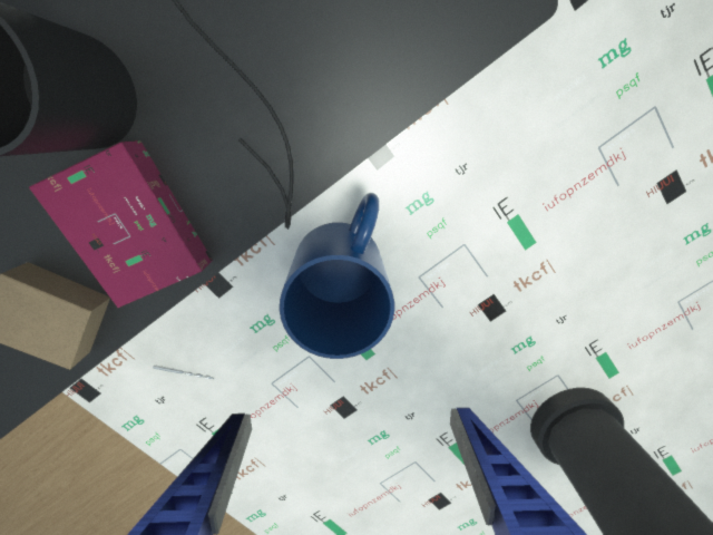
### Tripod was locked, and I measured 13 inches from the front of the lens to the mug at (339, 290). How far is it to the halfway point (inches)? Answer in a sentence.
Going by the figure you gave, it's 6.5 inches.

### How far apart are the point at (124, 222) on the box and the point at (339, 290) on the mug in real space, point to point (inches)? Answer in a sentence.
The distance from the point at (124, 222) on the box to the point at (339, 290) on the mug is 6.9 inches.

